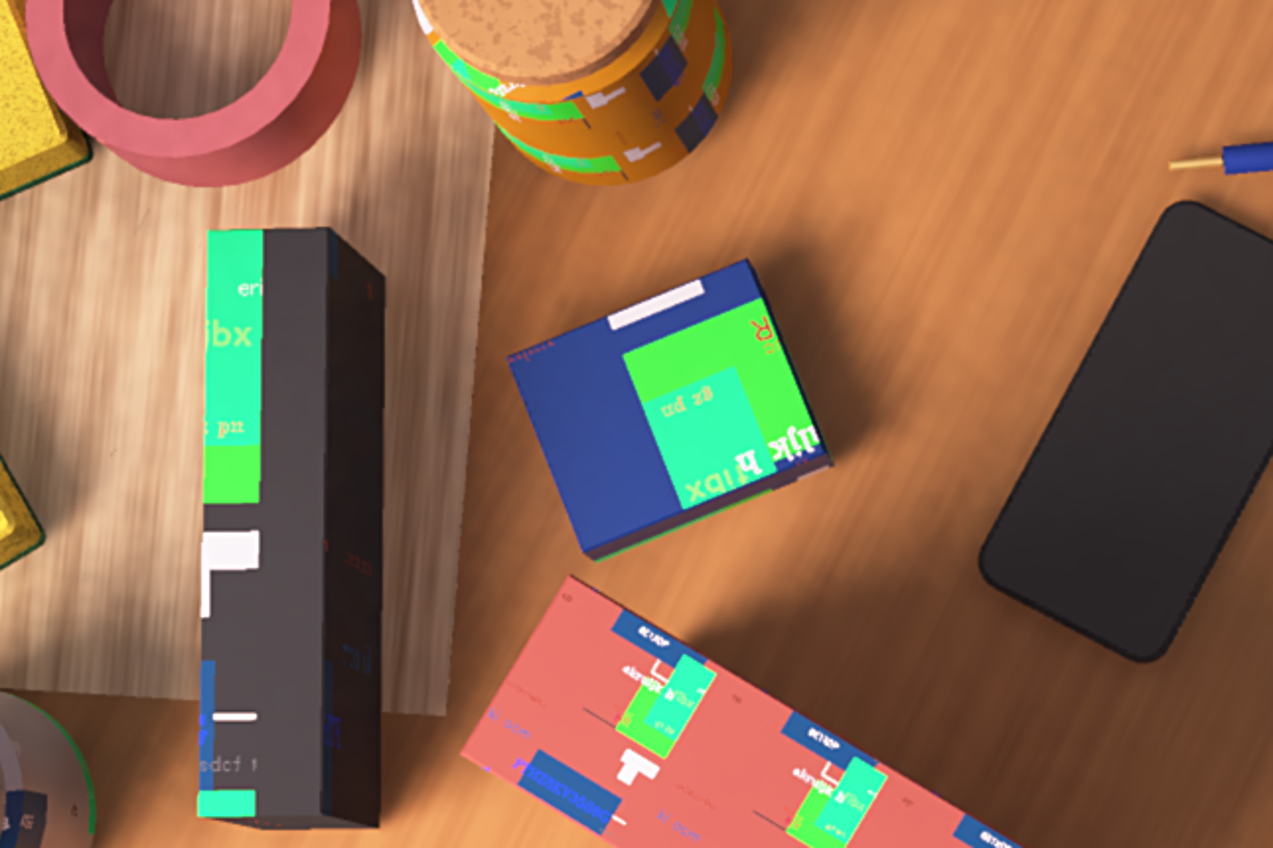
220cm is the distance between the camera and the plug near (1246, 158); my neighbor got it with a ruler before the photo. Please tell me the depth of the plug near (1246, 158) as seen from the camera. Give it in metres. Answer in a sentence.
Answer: The camera is 2.2 m from the plug near (1246, 158).
